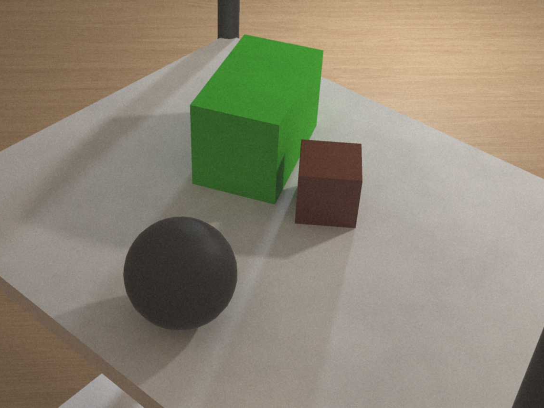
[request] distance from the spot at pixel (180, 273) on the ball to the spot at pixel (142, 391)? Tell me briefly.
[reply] Close to 6.1 cm.
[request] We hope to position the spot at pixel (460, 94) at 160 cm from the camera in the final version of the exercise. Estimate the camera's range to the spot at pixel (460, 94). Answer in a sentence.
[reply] The spot at pixel (460, 94) sits about 114 cm away.
